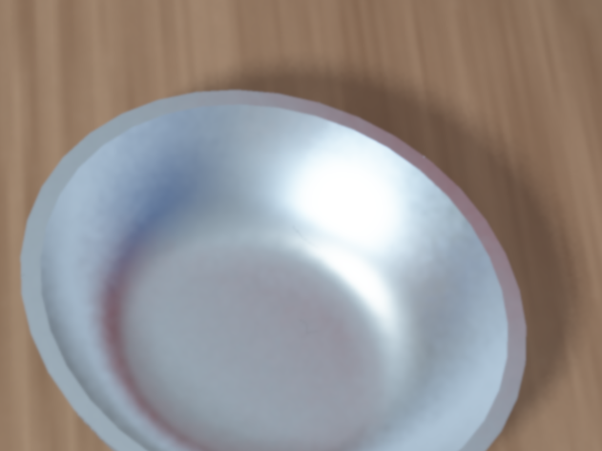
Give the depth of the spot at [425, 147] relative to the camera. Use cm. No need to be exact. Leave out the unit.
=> 41
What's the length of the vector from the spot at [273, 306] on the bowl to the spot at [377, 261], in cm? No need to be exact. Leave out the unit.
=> 2
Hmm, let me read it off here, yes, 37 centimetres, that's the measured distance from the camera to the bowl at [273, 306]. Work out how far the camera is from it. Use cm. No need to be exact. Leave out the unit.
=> 37
